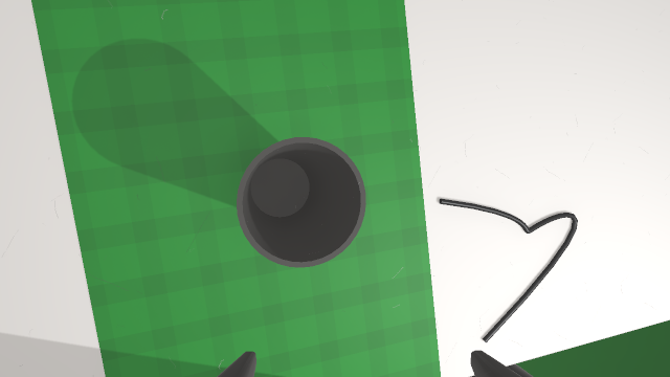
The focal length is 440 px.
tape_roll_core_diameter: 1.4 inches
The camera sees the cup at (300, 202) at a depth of 12.8 inches.
